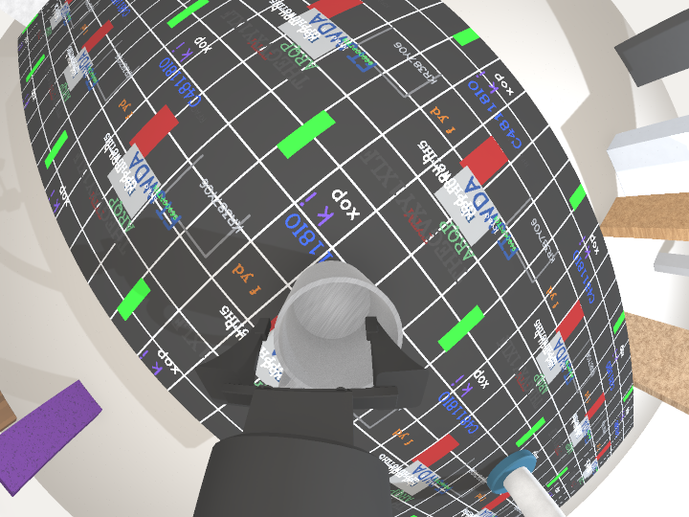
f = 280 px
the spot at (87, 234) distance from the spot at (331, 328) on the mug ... 30.8 centimeters
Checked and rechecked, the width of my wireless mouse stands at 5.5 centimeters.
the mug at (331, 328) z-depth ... 26 centimeters
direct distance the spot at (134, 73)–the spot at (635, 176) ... 233.4 centimeters
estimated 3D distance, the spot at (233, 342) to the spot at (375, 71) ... 31.4 centimeters
